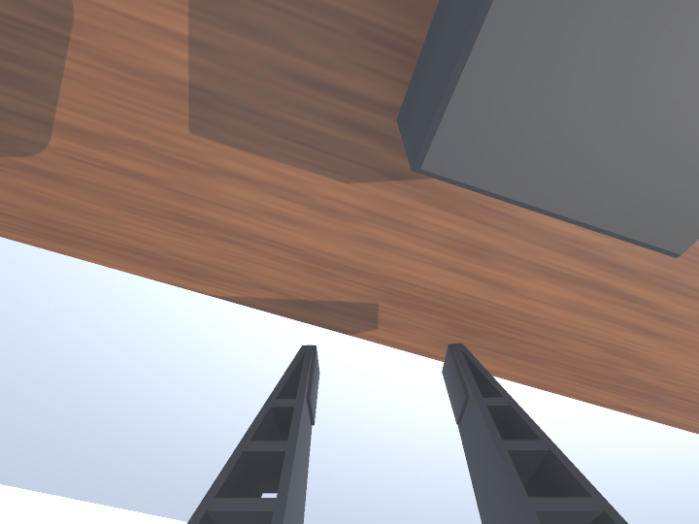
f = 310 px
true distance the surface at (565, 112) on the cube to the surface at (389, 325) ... 9 cm
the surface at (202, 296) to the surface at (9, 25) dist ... 144 cm
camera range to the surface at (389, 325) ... 12 cm
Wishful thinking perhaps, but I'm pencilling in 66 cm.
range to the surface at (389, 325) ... 12 cm
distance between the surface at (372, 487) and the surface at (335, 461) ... 47 cm
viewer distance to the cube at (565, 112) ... 4 cm
